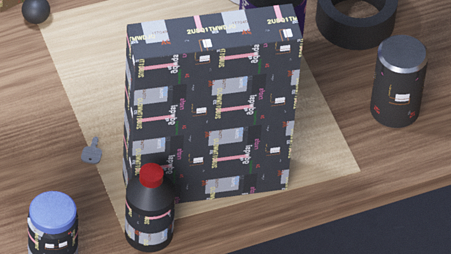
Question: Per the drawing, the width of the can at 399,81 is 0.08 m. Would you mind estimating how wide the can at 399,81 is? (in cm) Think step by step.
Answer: Actual size = 8.0 cm (your figure)
There's nothing to calculate: the width is 8.0 cm.
